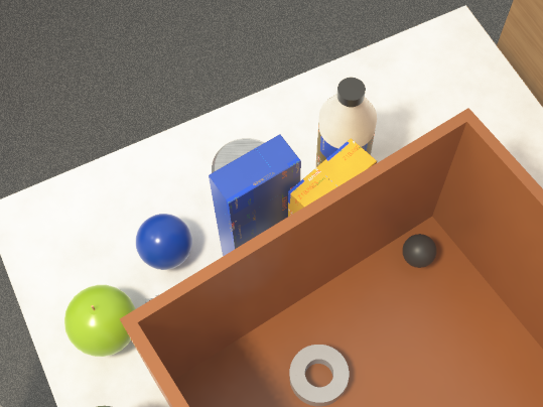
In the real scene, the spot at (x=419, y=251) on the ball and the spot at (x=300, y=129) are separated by 0.24 metres, point to point.
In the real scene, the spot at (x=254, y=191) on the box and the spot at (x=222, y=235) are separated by 0.13 metres, point to point.
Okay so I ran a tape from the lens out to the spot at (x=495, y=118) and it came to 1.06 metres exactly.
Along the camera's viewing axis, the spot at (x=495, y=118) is 1.06 metres out.
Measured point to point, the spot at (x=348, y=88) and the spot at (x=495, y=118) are 0.28 metres apart.
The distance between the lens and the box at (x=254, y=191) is 0.8 metres.
